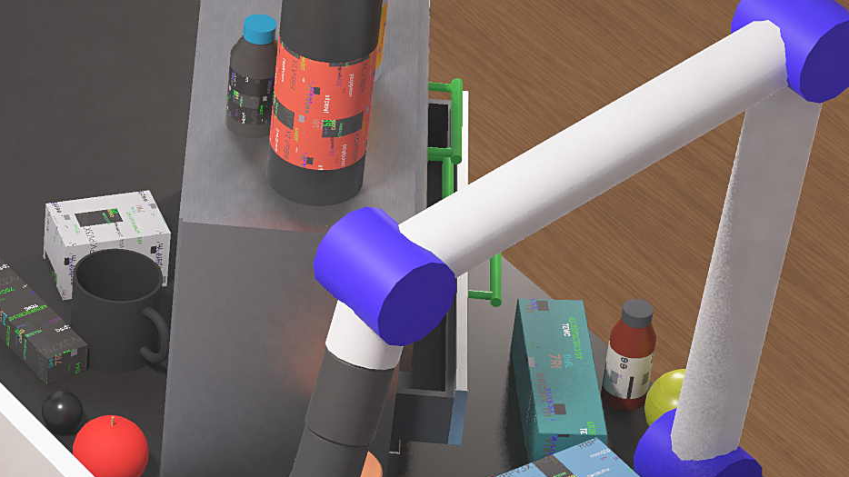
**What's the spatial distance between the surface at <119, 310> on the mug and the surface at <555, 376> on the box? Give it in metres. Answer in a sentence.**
In the real scene, the surface at <119, 310> on the mug and the surface at <555, 376> on the box are separated by 0.43 m, point to point.

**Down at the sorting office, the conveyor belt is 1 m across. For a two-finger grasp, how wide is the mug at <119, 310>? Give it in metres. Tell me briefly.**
Width-wise, the mug at <119, 310> comes in at 0.09 m.

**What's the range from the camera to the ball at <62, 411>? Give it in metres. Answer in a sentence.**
In camera coordinates, the ball at <62, 411> has a depth of 3.75 m.

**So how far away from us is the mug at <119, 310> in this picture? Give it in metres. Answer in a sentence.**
The camera is separated from the mug at <119, 310> by 3.81 m.

